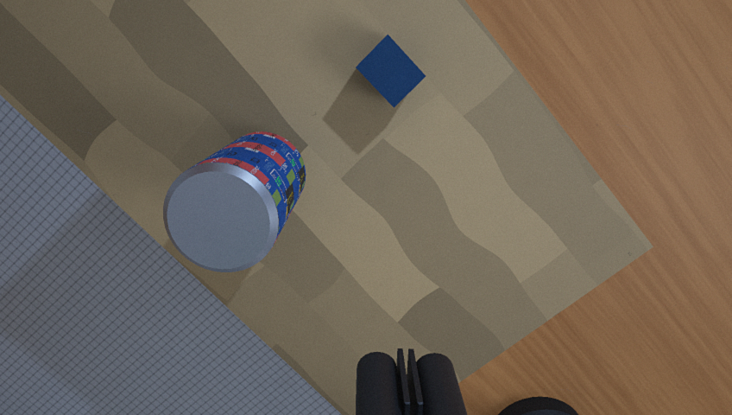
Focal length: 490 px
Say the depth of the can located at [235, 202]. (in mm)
270

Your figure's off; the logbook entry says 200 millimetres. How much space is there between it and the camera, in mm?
200

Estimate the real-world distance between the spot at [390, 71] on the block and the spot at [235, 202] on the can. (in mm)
102

